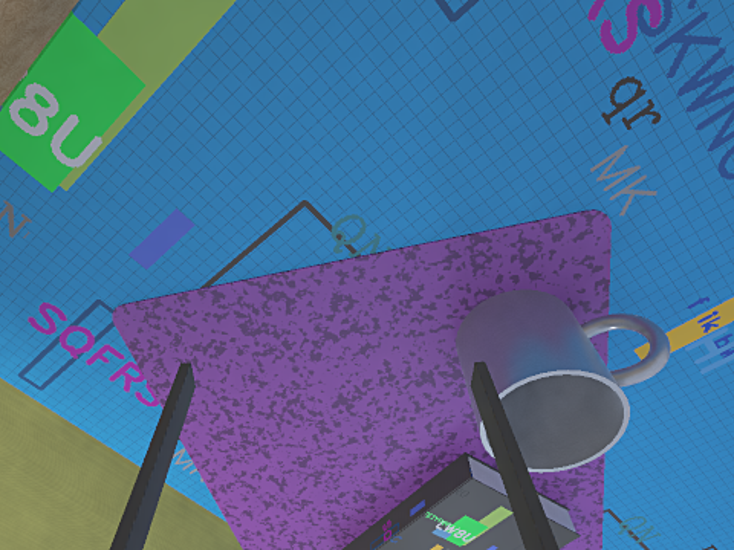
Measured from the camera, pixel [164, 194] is 30.6 cm away.
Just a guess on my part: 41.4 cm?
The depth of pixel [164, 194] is 30.6 cm.
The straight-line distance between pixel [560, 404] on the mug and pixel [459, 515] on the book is 14.5 cm.
